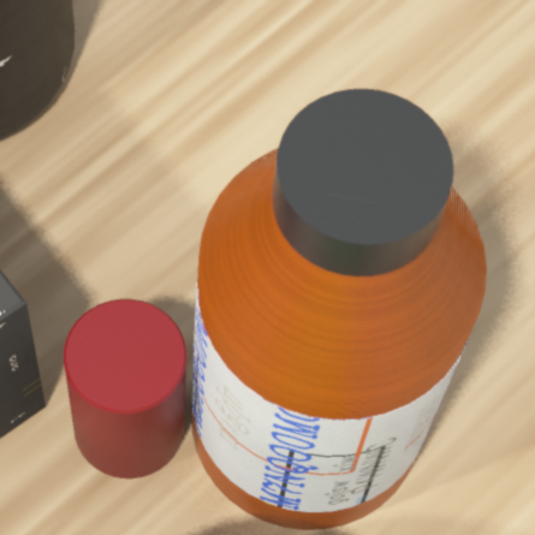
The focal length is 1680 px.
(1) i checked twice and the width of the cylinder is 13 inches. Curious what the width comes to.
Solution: Roughly 1 inch. The 13 inches figure must have the wrong number or unit.
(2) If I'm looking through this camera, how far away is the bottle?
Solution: 11.8 inches
